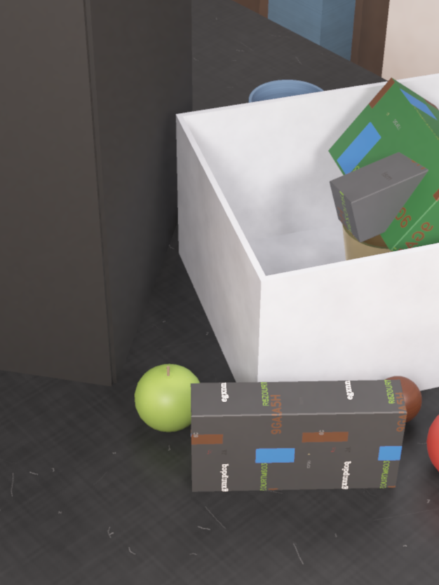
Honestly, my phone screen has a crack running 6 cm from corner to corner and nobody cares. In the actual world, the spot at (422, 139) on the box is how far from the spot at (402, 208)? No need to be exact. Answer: Roughly 7 cm.
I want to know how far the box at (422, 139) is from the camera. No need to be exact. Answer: Roughly 109 cm.
